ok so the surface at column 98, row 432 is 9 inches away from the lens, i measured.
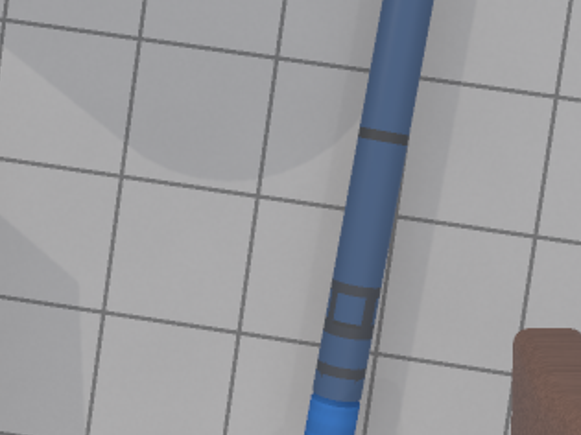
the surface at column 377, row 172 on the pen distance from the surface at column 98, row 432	3 inches
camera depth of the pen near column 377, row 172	8 inches
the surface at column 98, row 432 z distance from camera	9 inches
